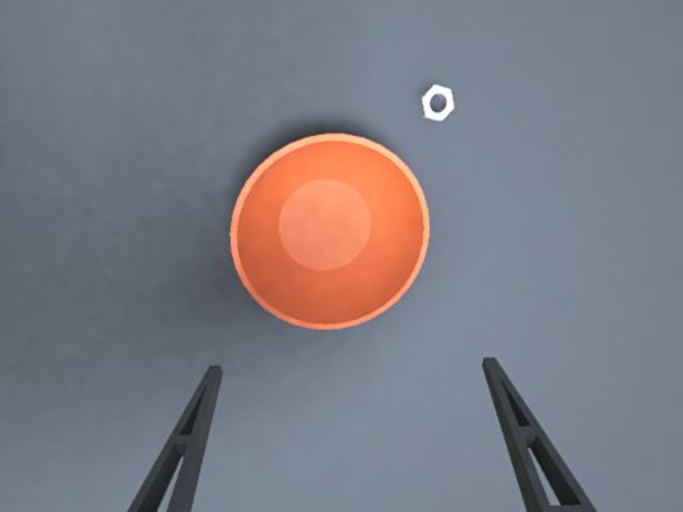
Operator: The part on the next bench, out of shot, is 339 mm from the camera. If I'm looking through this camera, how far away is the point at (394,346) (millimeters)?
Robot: 273 mm.
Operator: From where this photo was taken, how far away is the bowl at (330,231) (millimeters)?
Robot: 236 mm.
